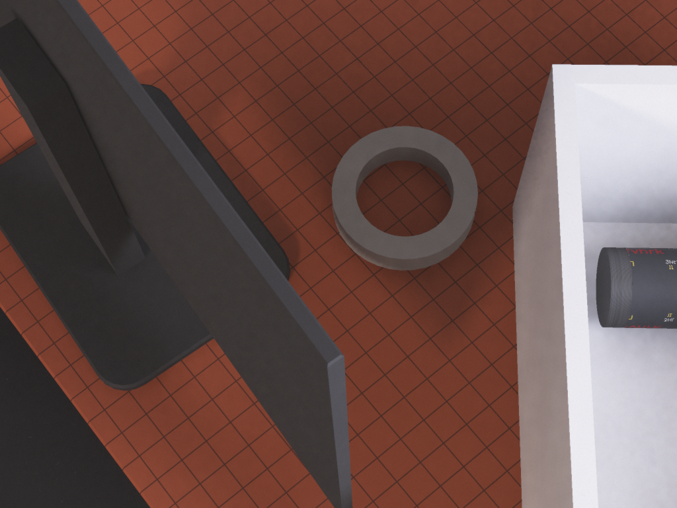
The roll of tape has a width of 0.11 metres.
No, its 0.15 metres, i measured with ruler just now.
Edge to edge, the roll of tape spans 0.15 metres.
